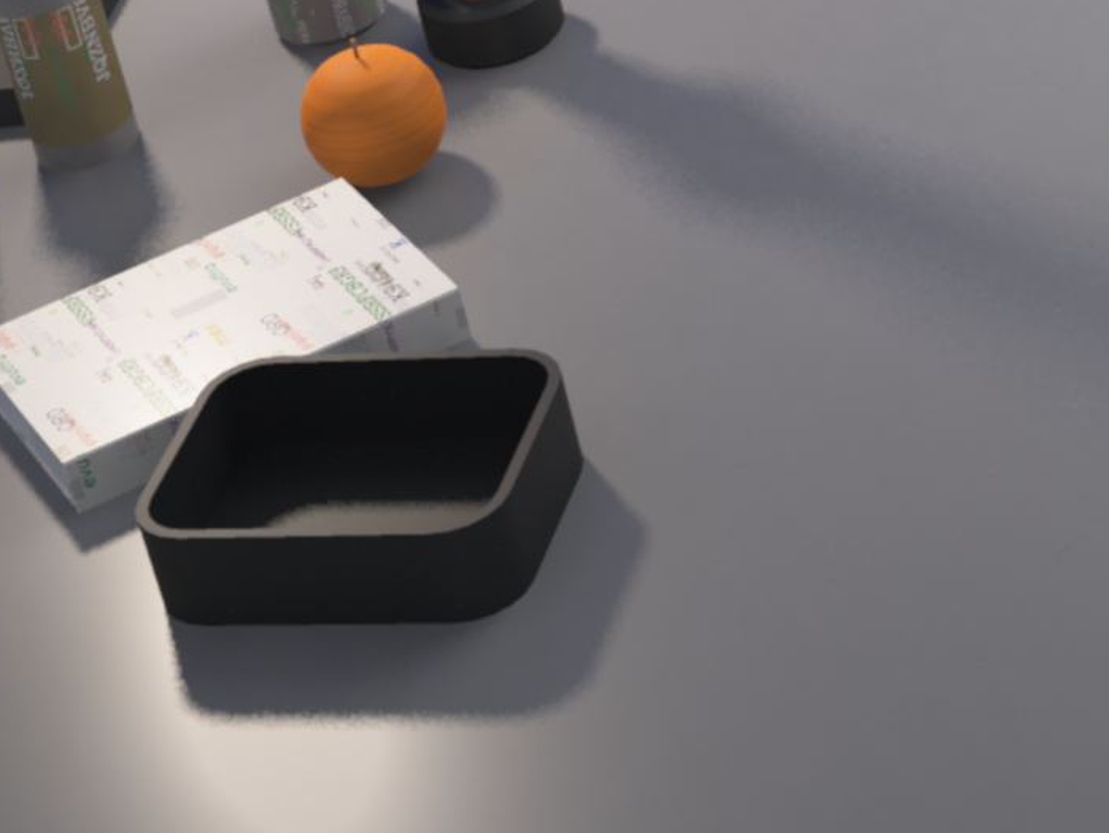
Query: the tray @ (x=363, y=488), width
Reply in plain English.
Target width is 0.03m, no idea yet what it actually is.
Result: 0.19m or so.
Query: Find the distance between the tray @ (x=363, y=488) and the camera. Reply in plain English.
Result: Close to 2.03m.
